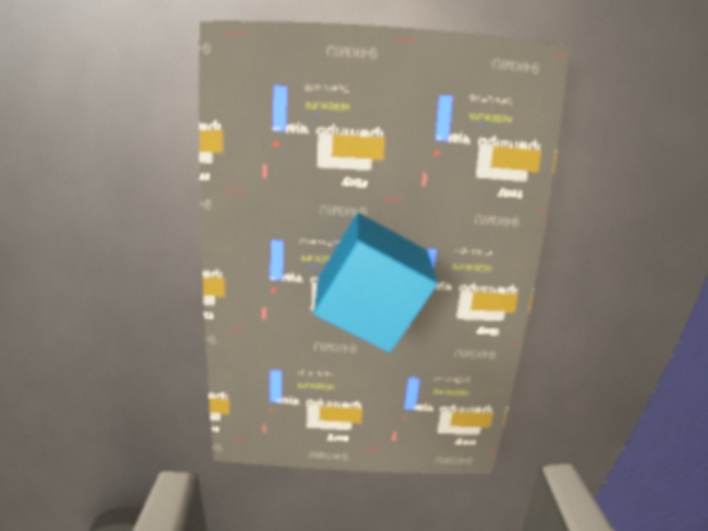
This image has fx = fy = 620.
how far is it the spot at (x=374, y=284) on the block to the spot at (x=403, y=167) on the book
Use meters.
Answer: 0.053 m
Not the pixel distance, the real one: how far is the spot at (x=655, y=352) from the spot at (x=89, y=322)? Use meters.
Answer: 0.316 m
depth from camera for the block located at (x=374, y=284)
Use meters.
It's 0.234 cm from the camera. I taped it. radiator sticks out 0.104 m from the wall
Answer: I think there's been a mix-up: it looks like 0.234 m, not 0.234 cm.
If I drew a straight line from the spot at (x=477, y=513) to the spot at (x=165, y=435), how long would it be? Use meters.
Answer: 0.201 m
